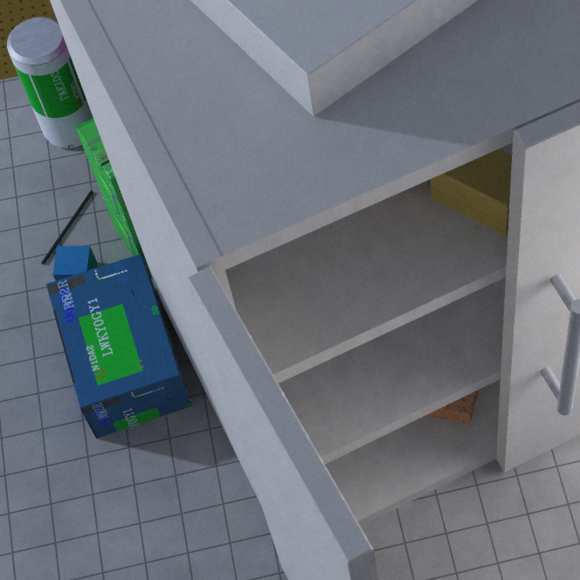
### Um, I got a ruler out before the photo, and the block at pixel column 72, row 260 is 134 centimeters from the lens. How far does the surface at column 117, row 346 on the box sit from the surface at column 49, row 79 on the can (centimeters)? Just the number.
26.9

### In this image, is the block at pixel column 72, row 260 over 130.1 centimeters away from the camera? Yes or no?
Yes.

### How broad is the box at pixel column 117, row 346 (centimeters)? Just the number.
8.8

